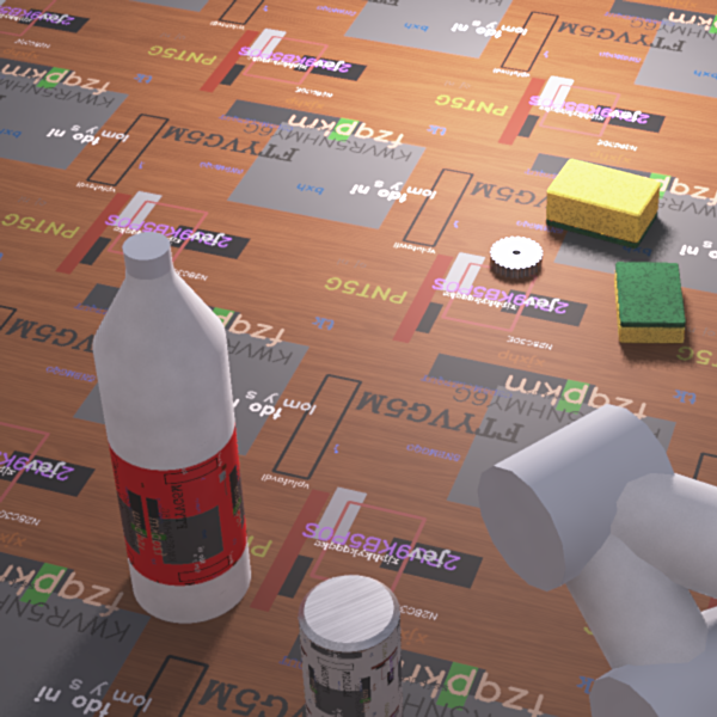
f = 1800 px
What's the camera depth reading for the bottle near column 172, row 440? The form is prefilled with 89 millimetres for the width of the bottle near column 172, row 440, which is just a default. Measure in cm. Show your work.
Physical size ≈ 8.5 cm
Opposite edges: (108, 437), (233, 416)
Size in pixels = √((233 − 108)² + (437 − 416)²) = 127 px
Distance = focal length × physical size / size in pixels = 1800 × 8.5 / 127 = 120.5 cm
